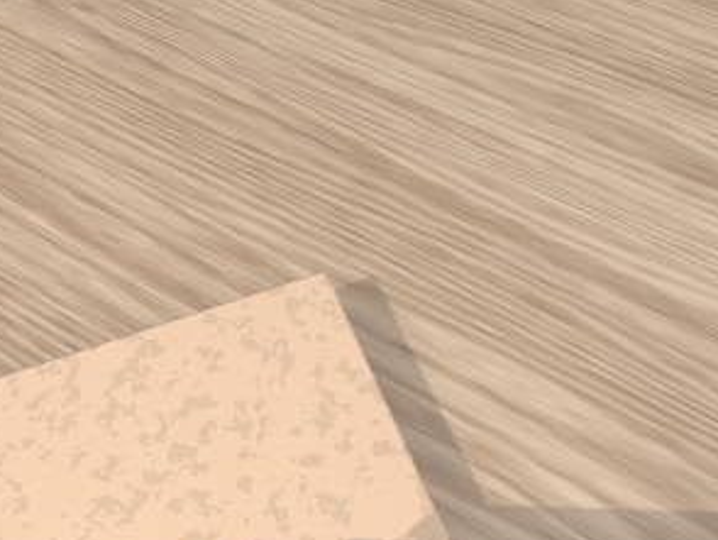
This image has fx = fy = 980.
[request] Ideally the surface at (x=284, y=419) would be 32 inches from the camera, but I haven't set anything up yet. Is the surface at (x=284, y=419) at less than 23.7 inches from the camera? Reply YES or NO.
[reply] YES.
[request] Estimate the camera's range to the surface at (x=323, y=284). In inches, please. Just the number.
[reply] 9.6
